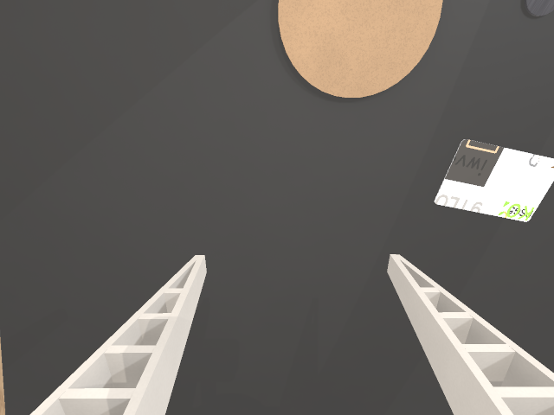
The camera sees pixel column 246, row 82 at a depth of 21.6 cm.
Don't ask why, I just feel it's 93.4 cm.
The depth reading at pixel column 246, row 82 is 21.6 cm.
